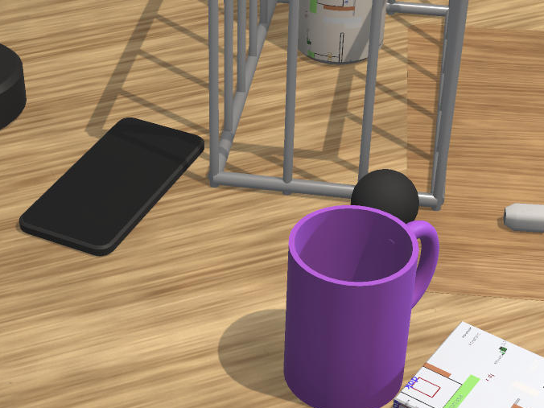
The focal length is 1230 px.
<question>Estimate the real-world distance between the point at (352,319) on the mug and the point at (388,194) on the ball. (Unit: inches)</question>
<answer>6.1 in</answer>
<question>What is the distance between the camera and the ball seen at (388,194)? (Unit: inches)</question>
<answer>29.8 in</answer>
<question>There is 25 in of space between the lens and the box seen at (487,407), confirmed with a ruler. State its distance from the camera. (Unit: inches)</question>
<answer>25 in</answer>
